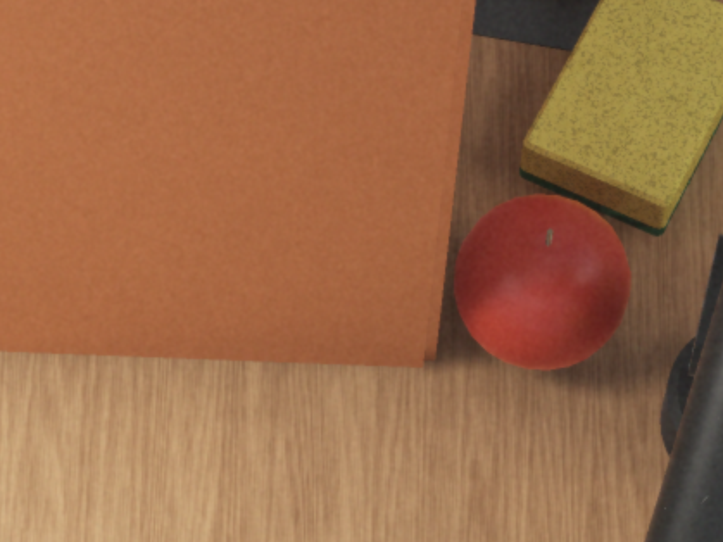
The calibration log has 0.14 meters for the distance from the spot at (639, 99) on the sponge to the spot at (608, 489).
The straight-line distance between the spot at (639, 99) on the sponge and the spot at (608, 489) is 0.14 meters.
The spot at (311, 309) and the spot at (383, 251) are 0.05 meters apart.
